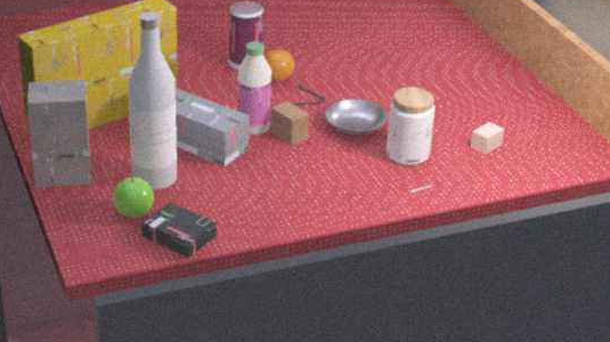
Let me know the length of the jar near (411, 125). About 0.4 ft
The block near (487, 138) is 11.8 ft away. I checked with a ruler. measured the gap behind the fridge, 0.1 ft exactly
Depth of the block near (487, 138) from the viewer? 11.8 ft
